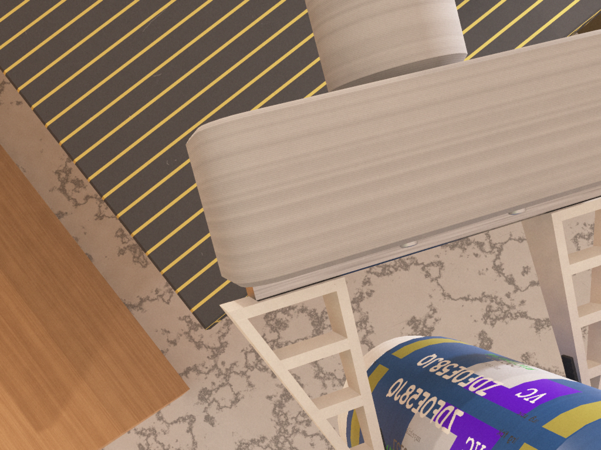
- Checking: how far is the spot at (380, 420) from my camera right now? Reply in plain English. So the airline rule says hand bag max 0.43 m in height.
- It's roughly 0.22 m from the lens.
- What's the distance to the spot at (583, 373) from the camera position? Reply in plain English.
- It's about 0.214 m away.
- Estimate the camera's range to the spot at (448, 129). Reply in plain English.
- Roughly 0.18 m.
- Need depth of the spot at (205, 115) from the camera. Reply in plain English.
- 0.522 m or so.
